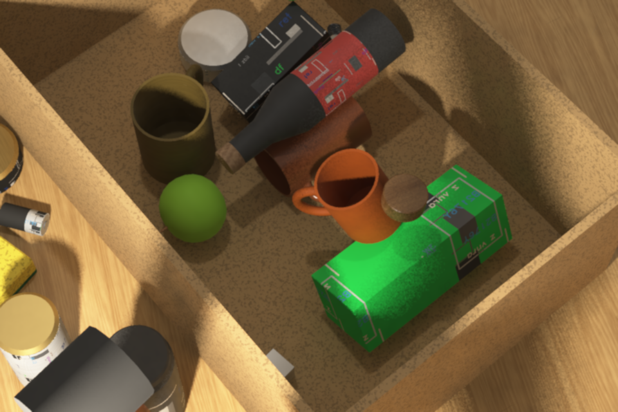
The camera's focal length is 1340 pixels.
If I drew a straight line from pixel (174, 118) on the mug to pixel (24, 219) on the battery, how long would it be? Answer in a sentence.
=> They're about 0.7 ft apart.
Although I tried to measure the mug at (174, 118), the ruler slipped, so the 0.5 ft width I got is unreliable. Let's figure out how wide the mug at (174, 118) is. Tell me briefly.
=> Somewhere near 0.3 ft.
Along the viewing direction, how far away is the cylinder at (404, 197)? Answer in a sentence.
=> I'd estimate 4.3 ft.
